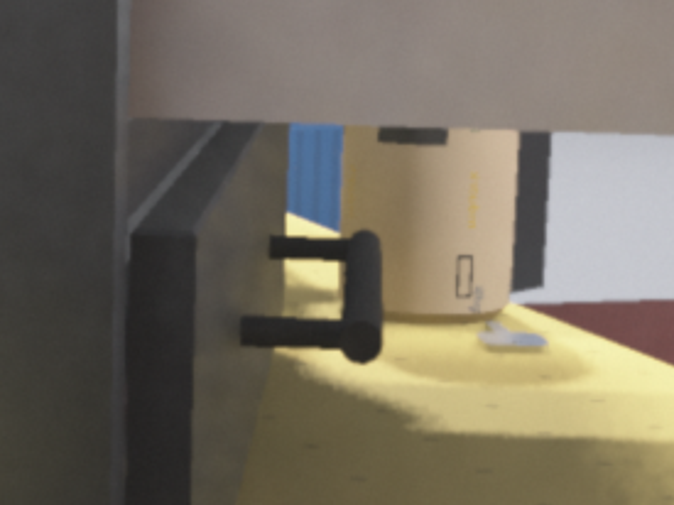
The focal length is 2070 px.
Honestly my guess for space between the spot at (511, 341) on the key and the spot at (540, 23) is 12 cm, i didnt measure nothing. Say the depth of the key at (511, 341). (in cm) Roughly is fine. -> 83
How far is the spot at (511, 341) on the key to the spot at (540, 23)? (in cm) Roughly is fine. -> 48
